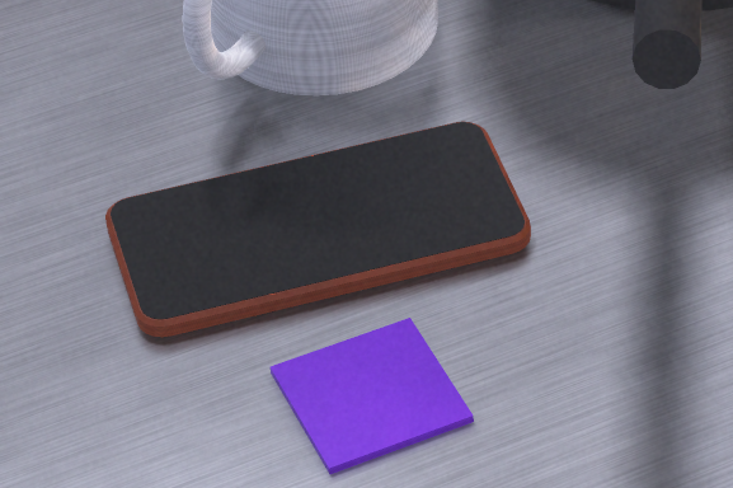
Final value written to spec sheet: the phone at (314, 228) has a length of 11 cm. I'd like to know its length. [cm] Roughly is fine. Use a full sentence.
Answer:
Along its longest axis, the phone at (314, 228) measures 11 cm.
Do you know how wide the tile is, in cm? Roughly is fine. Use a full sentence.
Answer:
The tile measures 4 cm across.
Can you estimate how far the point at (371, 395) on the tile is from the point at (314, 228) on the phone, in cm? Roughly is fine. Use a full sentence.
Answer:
The distance from the point at (314, 228) on the phone to the point at (371, 395) on the tile is 6 cm.
